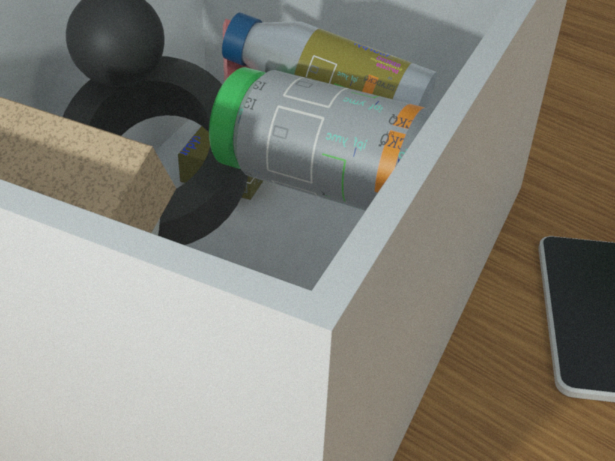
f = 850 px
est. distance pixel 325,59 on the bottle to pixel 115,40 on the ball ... 0.119 meters.
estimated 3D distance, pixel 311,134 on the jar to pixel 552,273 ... 0.252 meters.
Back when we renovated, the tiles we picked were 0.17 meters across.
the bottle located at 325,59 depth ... 0.492 meters.
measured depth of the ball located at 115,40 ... 0.473 meters.
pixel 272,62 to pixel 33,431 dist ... 0.243 meters.
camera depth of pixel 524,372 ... 0.545 meters.
